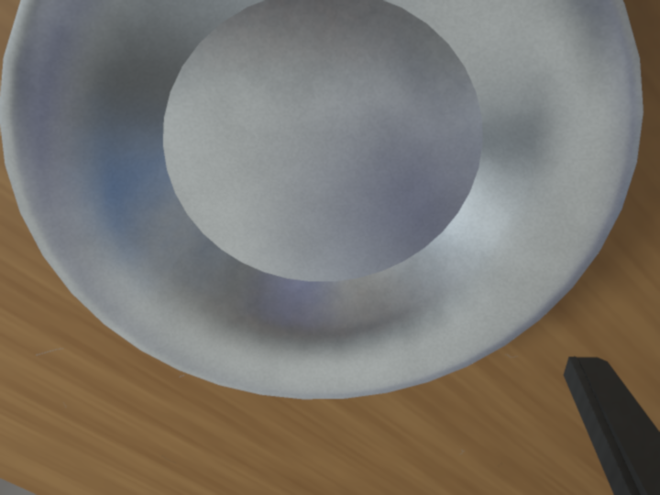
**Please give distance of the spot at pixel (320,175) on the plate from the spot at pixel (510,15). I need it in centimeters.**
6 centimetres

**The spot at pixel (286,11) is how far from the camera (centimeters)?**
14.1 centimetres

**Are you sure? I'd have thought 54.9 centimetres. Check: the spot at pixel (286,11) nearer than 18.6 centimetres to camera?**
Yep

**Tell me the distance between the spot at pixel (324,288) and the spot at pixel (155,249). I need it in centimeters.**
4.9 centimetres

